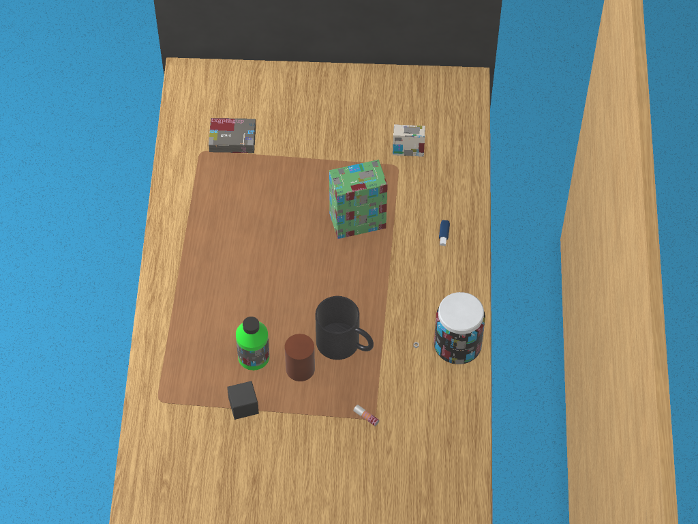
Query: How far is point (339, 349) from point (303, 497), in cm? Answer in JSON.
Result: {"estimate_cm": 29}
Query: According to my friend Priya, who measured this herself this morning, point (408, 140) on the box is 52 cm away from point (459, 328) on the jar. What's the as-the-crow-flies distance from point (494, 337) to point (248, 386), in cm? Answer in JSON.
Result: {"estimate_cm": 109}
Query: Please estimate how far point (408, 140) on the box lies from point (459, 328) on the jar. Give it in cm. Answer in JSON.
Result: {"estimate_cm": 52}
